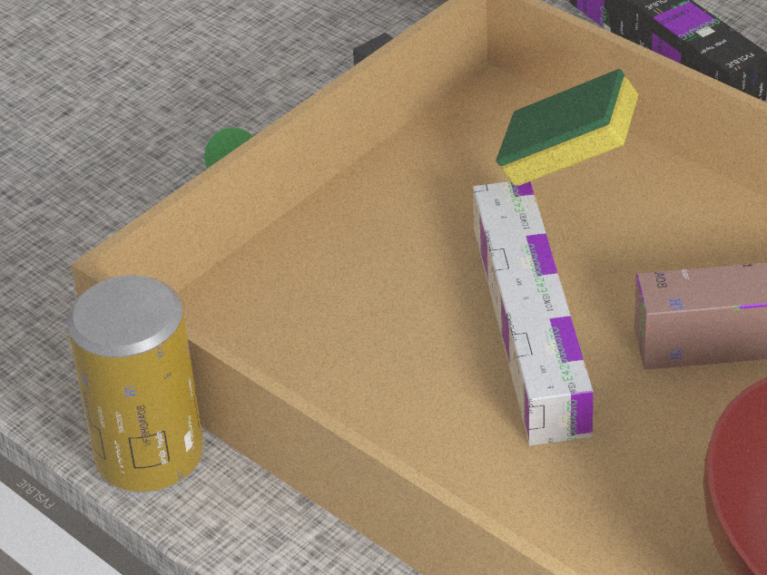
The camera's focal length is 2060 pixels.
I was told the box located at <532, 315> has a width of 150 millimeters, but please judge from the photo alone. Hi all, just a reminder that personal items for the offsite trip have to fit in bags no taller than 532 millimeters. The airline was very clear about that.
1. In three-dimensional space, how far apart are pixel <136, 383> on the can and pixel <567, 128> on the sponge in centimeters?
33.7
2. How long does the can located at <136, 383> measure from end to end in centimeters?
13.3
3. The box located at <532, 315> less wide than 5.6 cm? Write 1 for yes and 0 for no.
1
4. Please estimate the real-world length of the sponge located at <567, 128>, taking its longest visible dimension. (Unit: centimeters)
9.7
